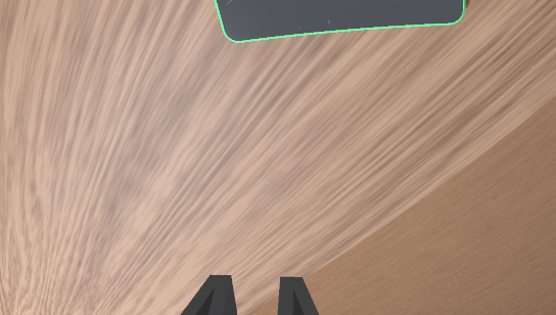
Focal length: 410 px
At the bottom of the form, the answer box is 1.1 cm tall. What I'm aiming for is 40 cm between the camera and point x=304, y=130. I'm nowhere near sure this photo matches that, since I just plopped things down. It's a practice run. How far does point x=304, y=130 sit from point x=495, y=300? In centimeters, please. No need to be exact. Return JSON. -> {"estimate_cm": 176}
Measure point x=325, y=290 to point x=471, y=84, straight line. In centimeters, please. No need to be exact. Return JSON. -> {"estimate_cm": 157}
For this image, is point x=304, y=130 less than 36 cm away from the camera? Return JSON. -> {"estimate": true}
